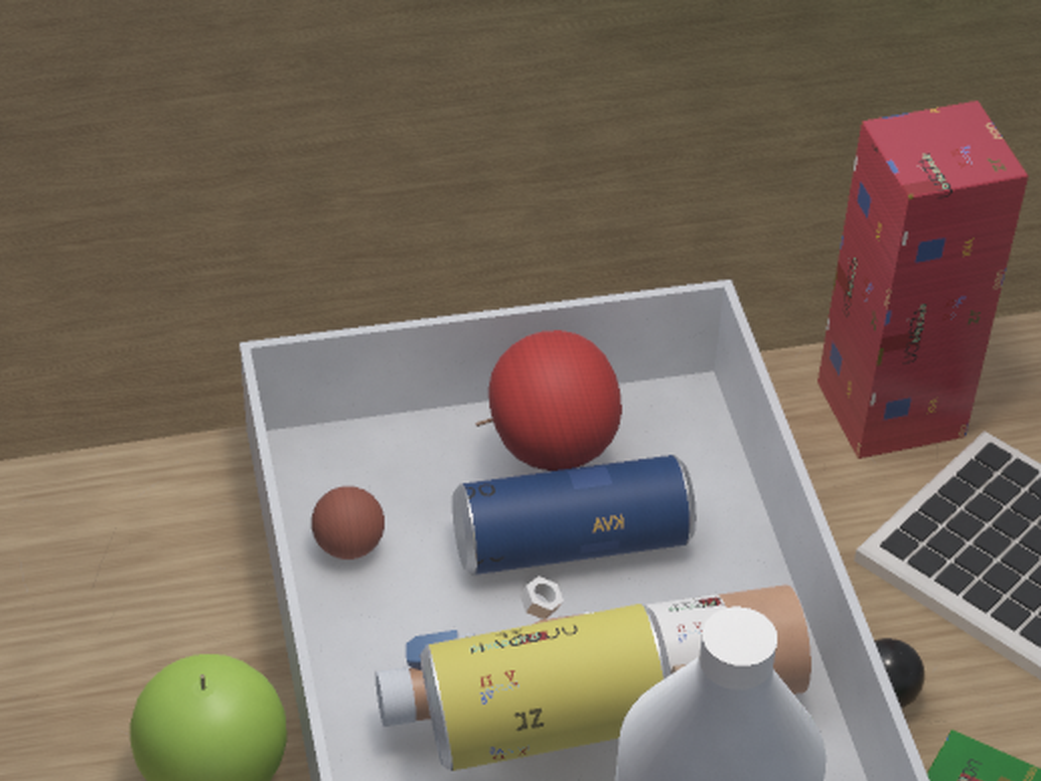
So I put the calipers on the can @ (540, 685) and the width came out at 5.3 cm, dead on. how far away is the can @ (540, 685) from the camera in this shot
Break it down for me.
Physical size ≈ 5.3 cm (given)
Endpoints: (537, 625), (561, 748)
Size in pixels = √((561 - 537)² + (748 - 625)²) = 125 px
Focal length ≈ 2380 px
Depth = focal length × physical size / size in pixels = 2380 × 5.3 / 125 = 100.9 cm
